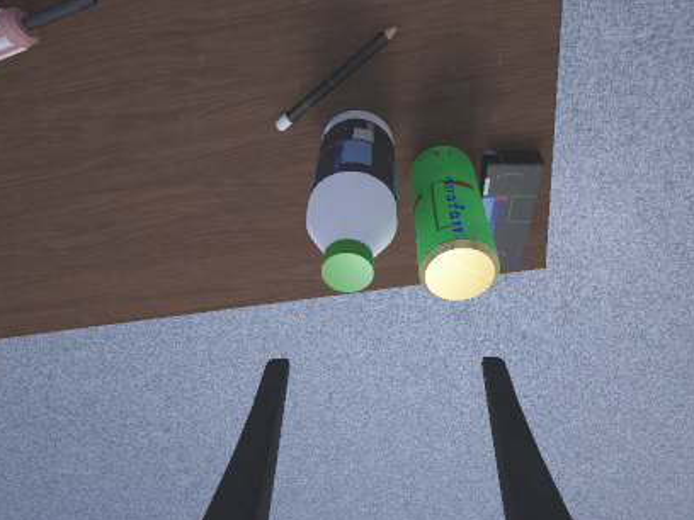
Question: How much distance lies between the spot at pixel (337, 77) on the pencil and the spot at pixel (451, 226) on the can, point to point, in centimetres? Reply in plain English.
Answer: The segment joining the spot at pixel (337, 77) on the pencil and the spot at pixel (451, 226) on the can has a length of 14.4 cm.

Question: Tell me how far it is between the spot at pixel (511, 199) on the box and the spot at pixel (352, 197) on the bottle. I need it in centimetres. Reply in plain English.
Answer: Going straight from the spot at pixel (511, 199) on the box to the spot at pixel (352, 197) on the bottle covers 16.9 cm.

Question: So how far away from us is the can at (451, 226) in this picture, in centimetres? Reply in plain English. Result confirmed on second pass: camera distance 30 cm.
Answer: The depth of the can at (451, 226) is 30 cm.

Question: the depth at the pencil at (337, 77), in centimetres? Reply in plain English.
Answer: Seen from the camera, the pencil at (337, 77) lies at a depth of 35.2 cm.

